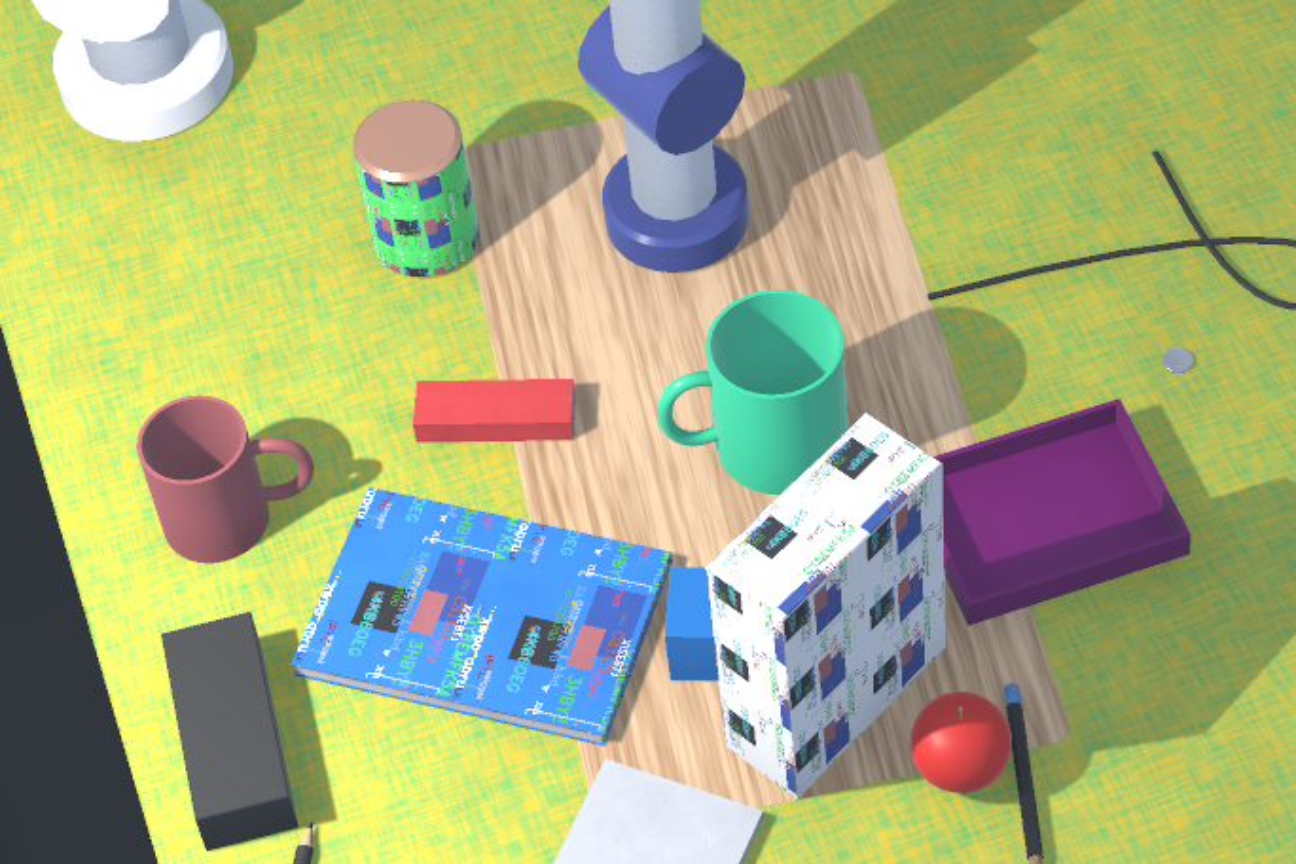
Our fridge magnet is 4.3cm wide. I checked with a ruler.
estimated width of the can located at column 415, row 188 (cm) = 7
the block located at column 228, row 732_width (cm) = 6
